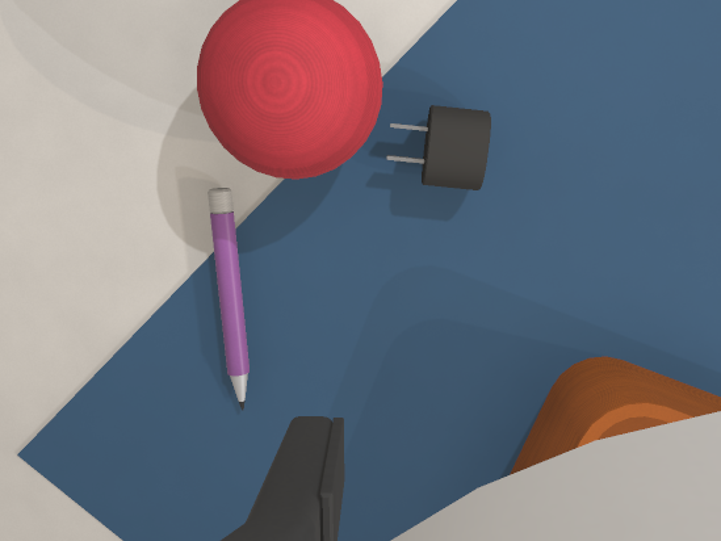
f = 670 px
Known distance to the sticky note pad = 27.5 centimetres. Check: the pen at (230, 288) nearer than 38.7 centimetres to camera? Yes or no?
Yes.
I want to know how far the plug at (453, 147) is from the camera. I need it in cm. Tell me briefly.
25.6 centimetres, roughly.
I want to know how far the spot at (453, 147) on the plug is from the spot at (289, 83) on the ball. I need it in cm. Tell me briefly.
Somewhere around 7.2 centimetres.
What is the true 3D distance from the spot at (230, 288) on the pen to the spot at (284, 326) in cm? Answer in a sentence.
My estimate is 3.1 centimetres.
